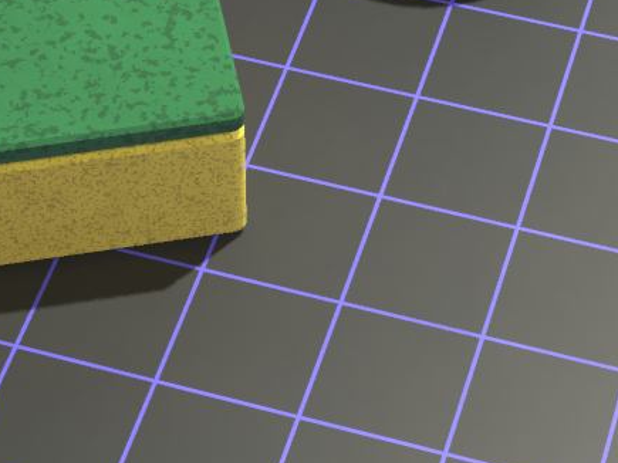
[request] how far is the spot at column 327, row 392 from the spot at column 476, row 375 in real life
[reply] Around 3.2 cm
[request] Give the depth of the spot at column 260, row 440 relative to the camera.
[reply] Around 53.8 cm
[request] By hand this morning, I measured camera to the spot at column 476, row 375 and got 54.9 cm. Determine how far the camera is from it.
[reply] 54.9 cm
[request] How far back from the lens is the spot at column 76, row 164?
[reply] Around 54.4 cm
